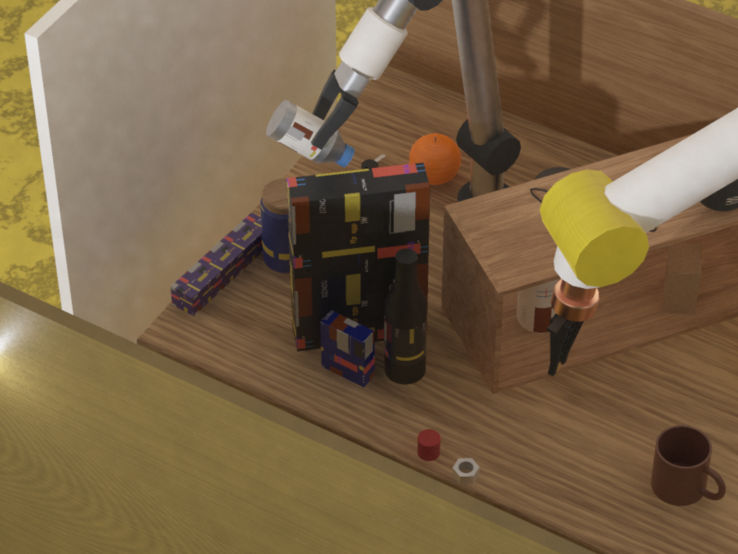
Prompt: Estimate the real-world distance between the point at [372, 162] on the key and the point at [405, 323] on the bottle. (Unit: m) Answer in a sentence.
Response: A straight line from the point at [372, 162] on the key to the point at [405, 323] on the bottle would be 0.48 metres long.

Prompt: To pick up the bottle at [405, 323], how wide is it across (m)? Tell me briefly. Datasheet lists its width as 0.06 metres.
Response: The bottle at [405, 323] measures 0.06 metres across.

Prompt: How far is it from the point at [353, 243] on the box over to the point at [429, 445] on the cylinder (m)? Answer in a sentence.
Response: The straight-line distance between the point at [353, 243] on the box and the point at [429, 445] on the cylinder is 0.3 metres.

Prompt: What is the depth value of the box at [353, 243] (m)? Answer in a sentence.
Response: In camera coordinates, the box at [353, 243] has a depth of 3.42 metres.

